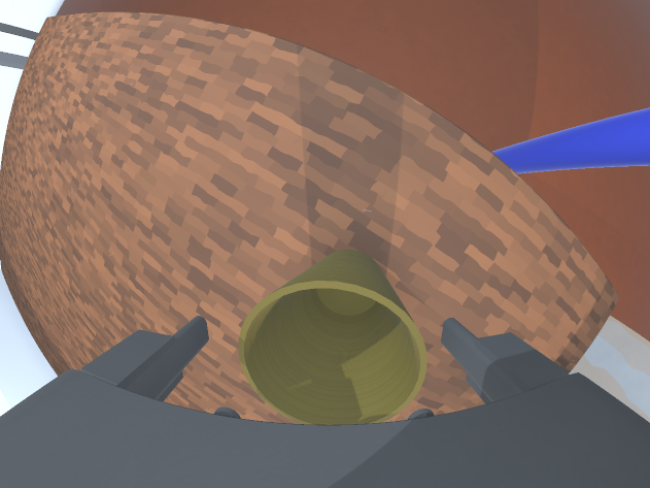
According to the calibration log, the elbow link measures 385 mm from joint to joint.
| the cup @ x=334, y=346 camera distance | 176 mm |
